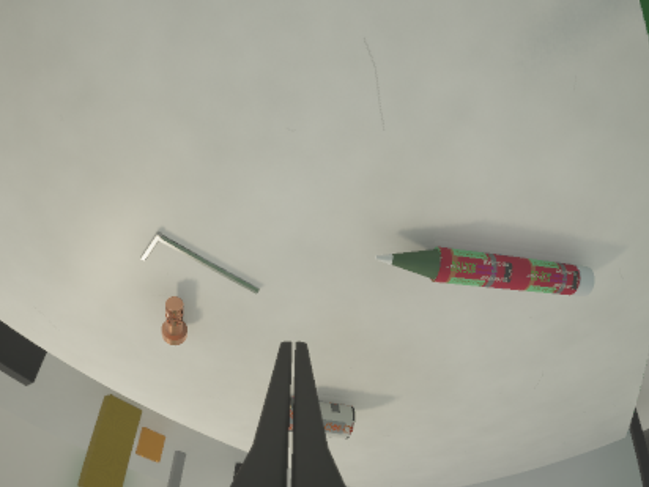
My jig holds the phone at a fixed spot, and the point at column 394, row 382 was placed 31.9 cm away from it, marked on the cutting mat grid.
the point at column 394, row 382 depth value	31.9 cm.
